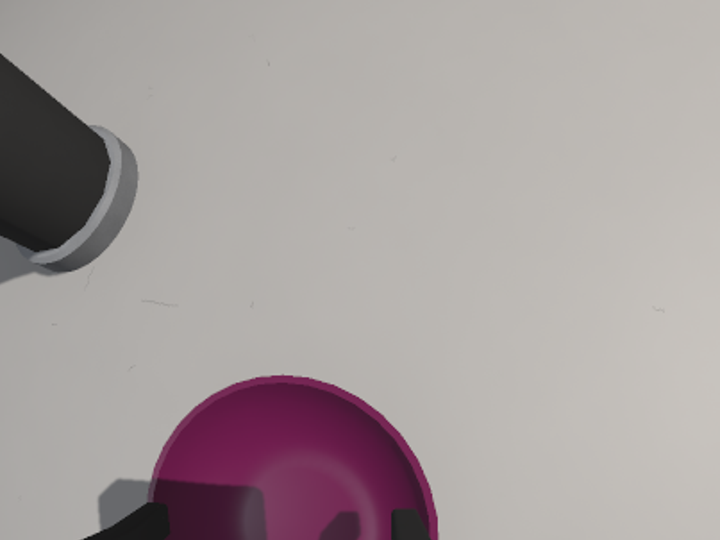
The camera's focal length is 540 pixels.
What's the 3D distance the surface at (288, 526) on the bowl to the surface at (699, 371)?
~19 cm
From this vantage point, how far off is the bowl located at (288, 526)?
~21 cm
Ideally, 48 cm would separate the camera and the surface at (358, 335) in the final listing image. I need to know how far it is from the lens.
~23 cm
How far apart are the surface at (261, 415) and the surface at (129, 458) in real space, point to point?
~8 cm
